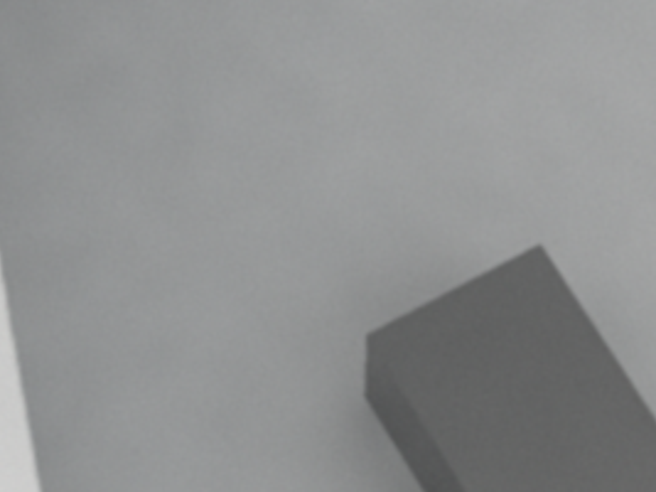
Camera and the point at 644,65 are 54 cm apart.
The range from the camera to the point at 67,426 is 51.4 cm.
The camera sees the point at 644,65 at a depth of 54 cm.
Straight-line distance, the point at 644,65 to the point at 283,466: 8.6 cm.
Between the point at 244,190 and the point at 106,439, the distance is 4.5 cm.
